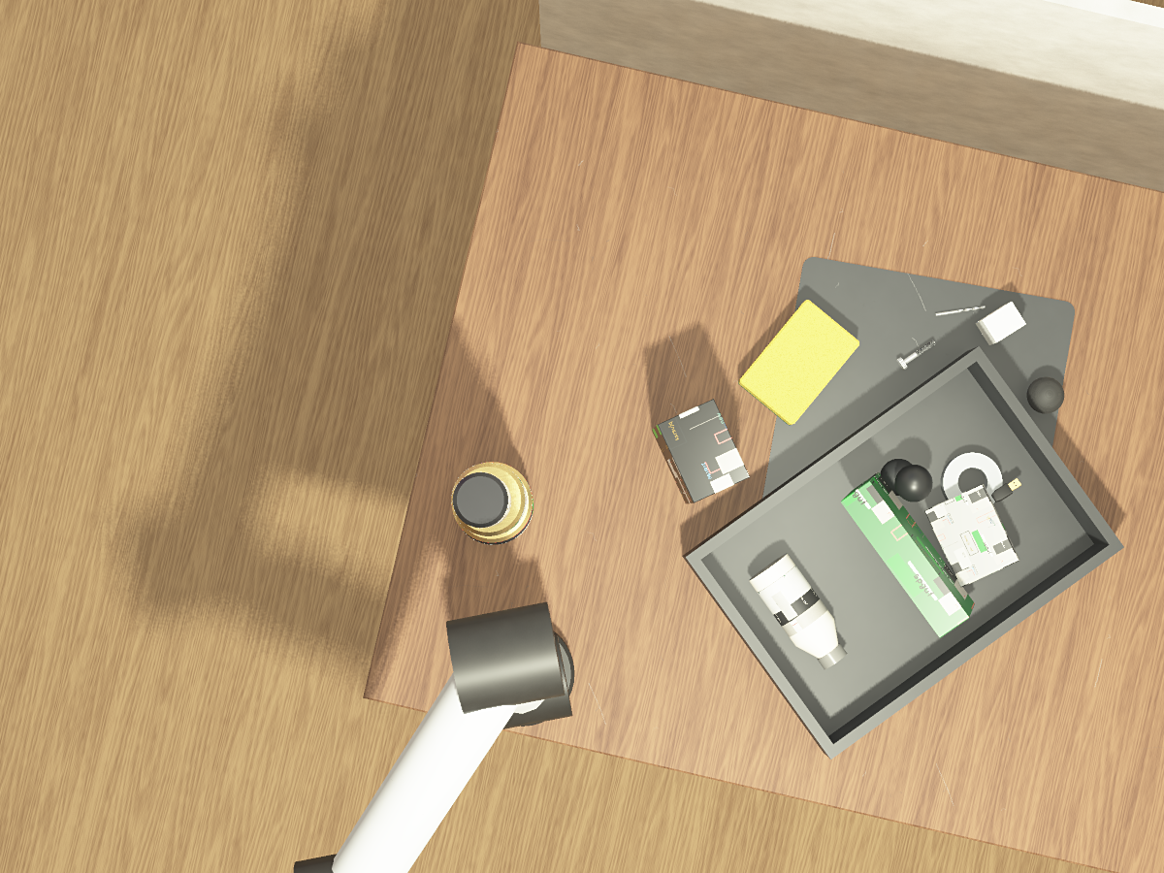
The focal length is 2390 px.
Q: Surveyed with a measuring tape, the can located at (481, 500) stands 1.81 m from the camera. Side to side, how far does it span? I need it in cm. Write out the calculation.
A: Depth = 181.0 cm, as given
Opposite edges: (453, 500), (510, 500)
Apparent size = 510 - 453 = 57 px
True size = depth · apparent size / focal length = 181.0 · 57 / 2390 = 4.3 cm
